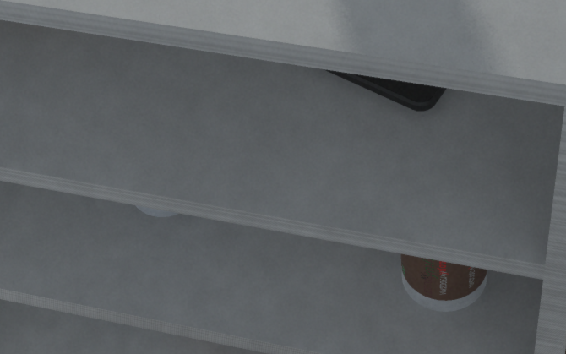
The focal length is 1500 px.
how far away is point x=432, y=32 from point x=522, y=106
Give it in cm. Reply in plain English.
Measured point to point, point x=522, y=106 and point x=432, y=32 are 18.6 cm apart.

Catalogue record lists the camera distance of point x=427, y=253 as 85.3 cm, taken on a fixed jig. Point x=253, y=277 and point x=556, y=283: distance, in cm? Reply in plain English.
Going straight from point x=253, y=277 to point x=556, y=283 covers 25.2 cm.

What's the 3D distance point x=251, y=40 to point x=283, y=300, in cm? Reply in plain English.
The 3D distance between point x=251, y=40 and point x=283, y=300 comes to 32.2 cm.

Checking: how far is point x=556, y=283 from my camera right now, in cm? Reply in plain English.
Relative to the camera, point x=556, y=283 sits at a depth of 84.3 cm.

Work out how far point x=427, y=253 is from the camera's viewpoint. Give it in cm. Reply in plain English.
Relative to the camera, point x=427, y=253 sits at a depth of 85.3 cm.

